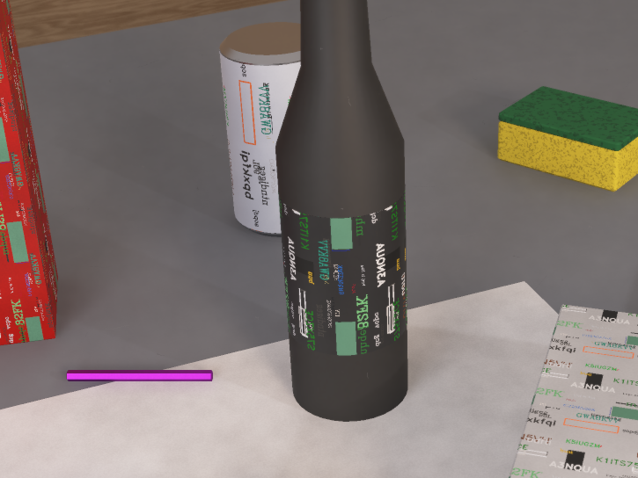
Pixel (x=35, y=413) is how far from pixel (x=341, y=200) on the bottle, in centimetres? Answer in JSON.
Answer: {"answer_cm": 20.4}
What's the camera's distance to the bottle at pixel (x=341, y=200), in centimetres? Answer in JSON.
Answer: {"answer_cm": 55.6}
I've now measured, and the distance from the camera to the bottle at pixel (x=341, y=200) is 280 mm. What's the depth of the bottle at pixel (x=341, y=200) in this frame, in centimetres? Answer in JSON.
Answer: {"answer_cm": 28}
